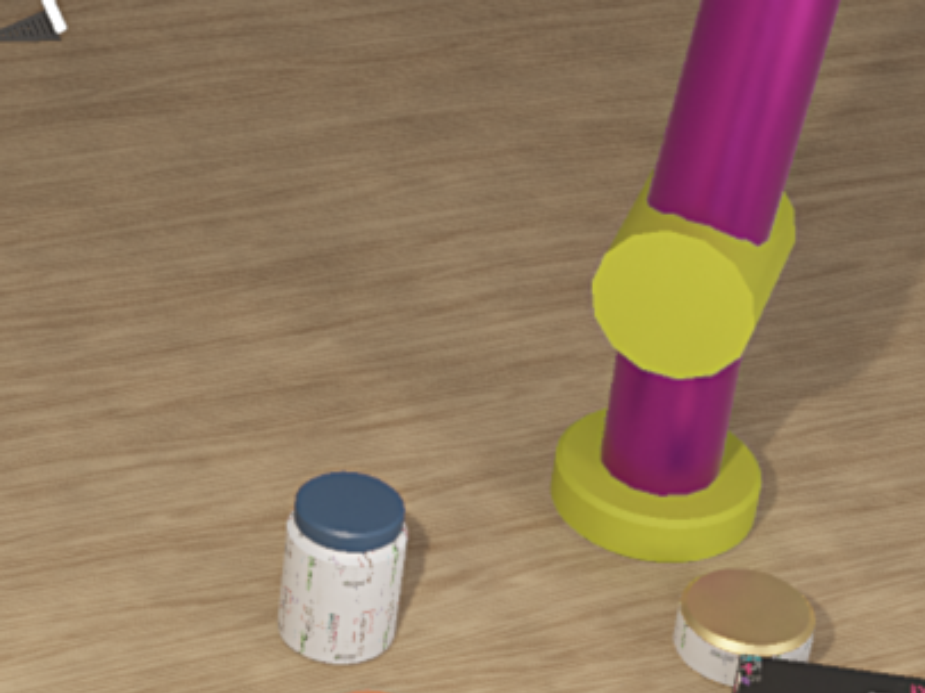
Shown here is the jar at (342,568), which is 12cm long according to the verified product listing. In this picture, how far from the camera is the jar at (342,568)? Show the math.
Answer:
True size = 12.0 cm (your figure)
Endpoints: (330, 663), (354, 473)
Apparent size = √((354 − 330)² + (663 − 473)²) = 192 px
Focal length ≈ 3470 px
Distance from the camera = focal length × true size ÷ apparent size = 3470 × 12.0 ÷ 192 = 216.9 cm
